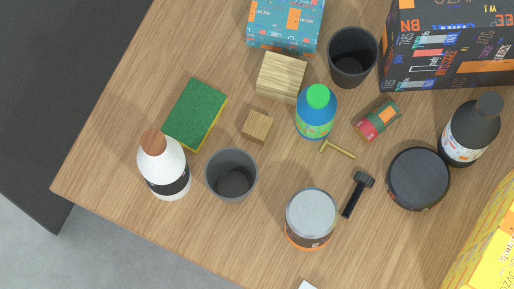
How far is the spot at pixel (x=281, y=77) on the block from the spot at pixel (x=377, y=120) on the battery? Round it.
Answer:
14 cm
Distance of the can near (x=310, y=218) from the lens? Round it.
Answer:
140 cm
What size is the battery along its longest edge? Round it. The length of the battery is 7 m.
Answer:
Roughly 7 cm. The 7 m figure must have the wrong number or unit.
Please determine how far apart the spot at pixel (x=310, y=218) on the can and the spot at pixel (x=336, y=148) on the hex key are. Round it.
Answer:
17 cm
